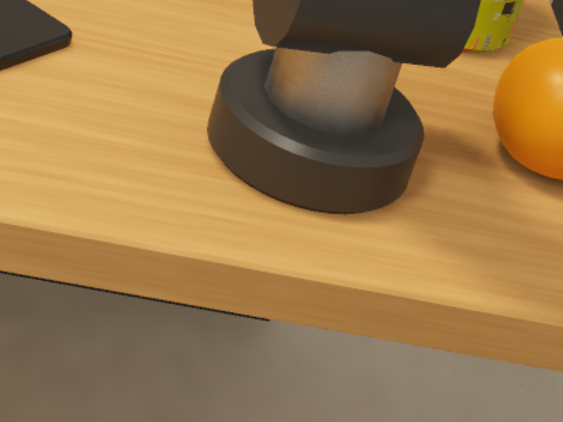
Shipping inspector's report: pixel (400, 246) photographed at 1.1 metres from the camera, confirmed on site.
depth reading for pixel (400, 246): 1.1 metres
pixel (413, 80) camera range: 1.28 metres
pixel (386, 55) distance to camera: 1.08 metres
